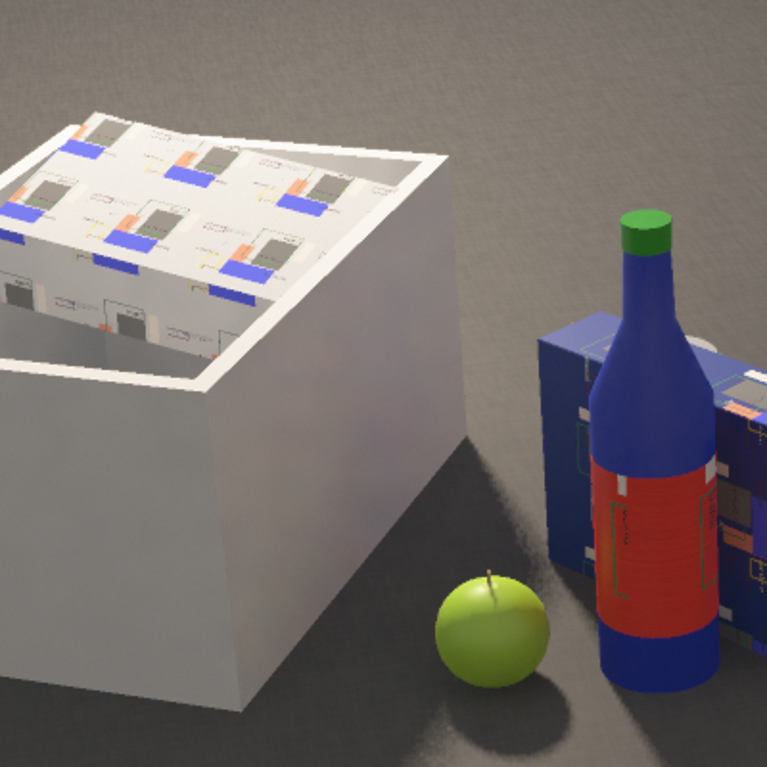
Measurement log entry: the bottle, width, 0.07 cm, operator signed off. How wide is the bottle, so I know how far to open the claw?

About 0.07 m, going by the photo. Is 0.07 cm a typo?

